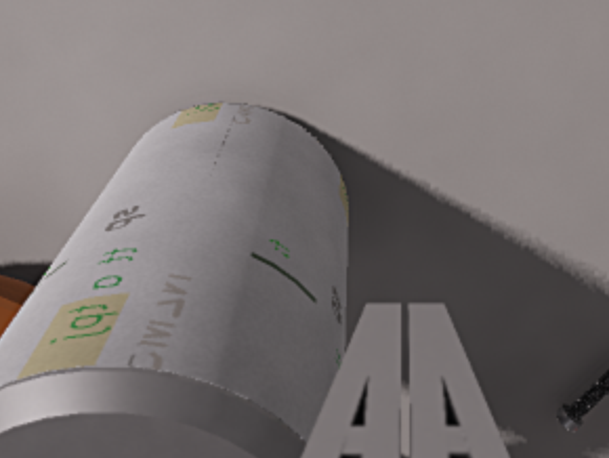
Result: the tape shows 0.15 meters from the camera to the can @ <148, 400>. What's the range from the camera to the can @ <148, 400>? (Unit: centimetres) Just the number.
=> 15
